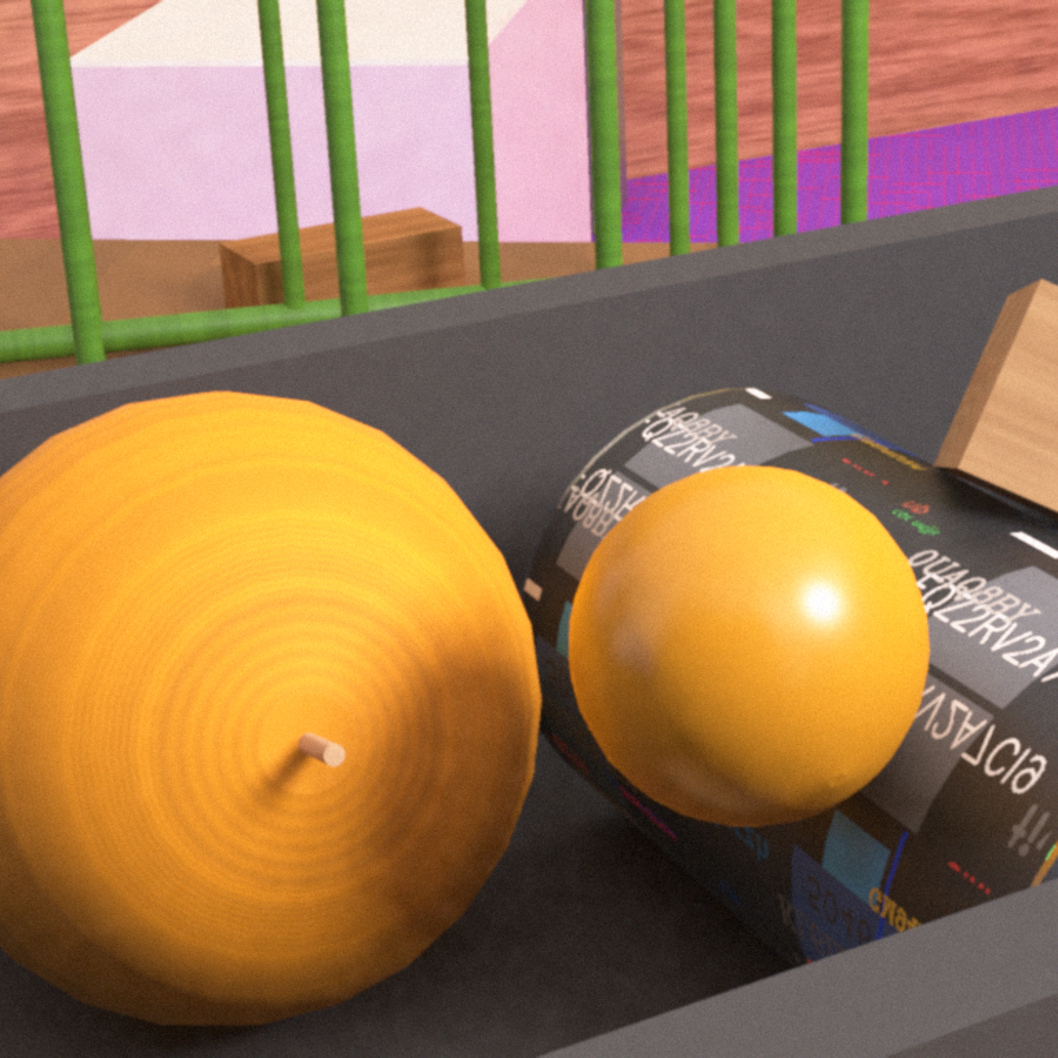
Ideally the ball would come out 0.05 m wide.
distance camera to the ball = 0.243 m
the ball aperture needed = 0.039 m
